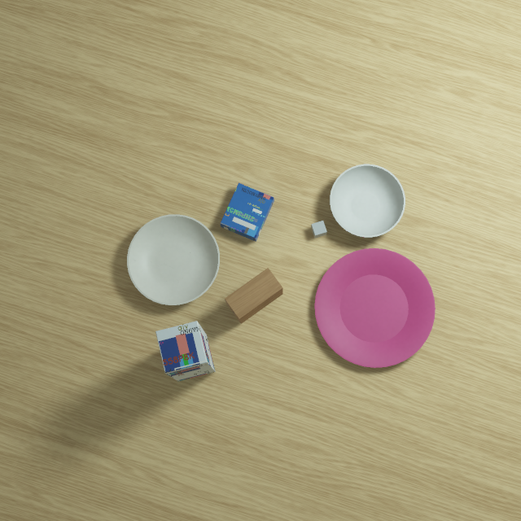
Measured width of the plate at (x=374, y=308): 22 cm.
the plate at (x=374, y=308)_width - 22 cm
